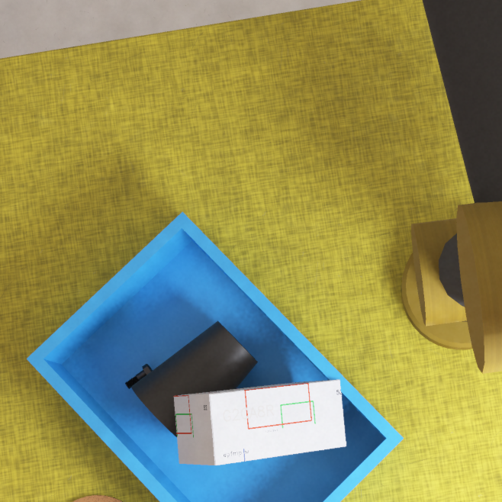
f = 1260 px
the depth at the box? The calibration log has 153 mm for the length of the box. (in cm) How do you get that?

Physical span ~ 15.3 cm (given)
Endpoints: (177, 432), (342, 414)
Span in the image = sqrt((342 - 177)**2 + (432 - 414)**2) = 166 px
Depth = focal length * physical span / span in the image = 1260 * 15.3 / 166 = 116.1 cm
